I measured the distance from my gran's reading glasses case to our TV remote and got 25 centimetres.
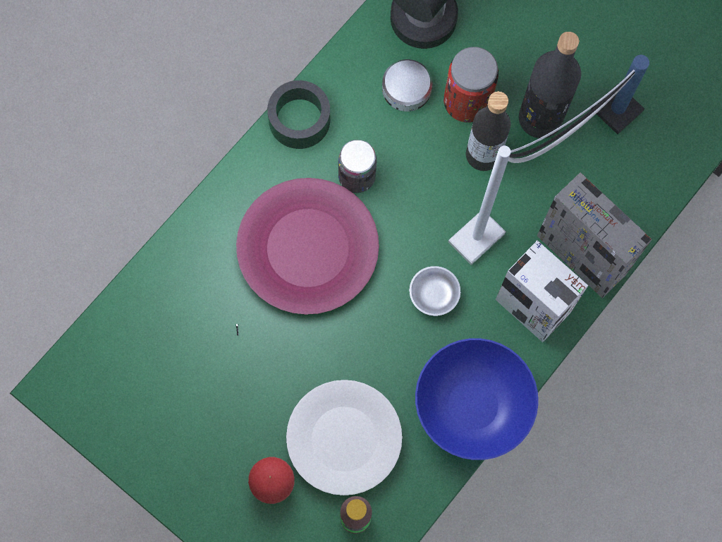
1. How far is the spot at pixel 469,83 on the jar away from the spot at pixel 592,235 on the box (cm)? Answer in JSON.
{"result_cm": 33}
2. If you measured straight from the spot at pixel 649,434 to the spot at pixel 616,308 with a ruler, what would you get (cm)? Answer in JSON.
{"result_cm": 30}
